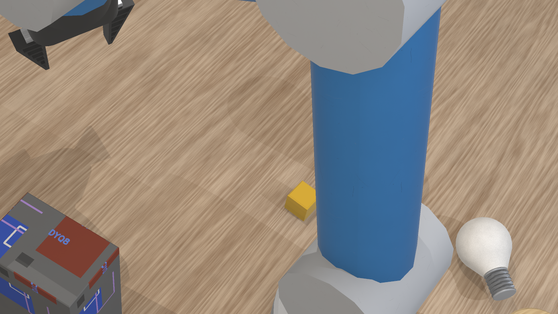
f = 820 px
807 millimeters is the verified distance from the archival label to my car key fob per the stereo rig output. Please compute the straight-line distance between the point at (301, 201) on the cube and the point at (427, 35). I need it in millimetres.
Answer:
397 millimeters
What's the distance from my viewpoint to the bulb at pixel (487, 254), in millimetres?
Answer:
846 millimeters
